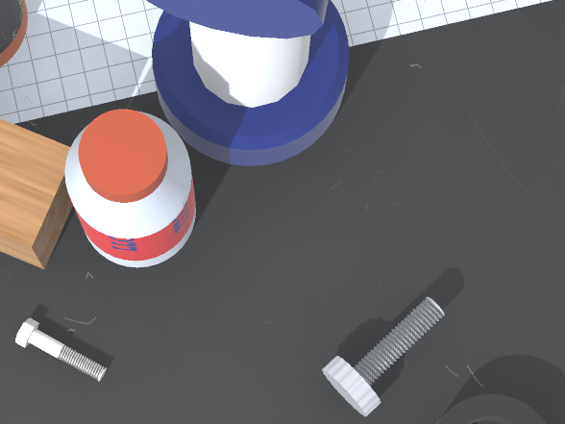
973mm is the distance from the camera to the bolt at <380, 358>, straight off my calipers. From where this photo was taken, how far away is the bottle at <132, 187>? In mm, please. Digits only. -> 876
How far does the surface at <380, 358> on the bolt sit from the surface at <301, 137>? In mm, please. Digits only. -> 114
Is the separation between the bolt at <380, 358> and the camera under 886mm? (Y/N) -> N
